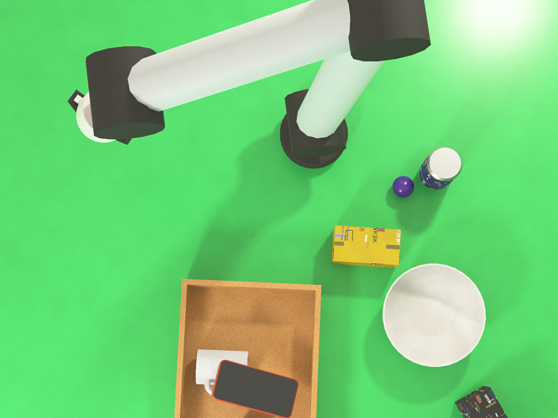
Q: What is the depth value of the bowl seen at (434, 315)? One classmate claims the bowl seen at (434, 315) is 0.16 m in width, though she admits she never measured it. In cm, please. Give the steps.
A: Physical size ≈ 19.0 cm
Opposite edges: (383, 315), (485, 315)
Size in the image = 485 - 383 = 102 px
Focal length ≈ 1090 px
Distance from the camera = focal length × physical size / size in the image = 1090 × 19.0 / 102 = 203.0 cm
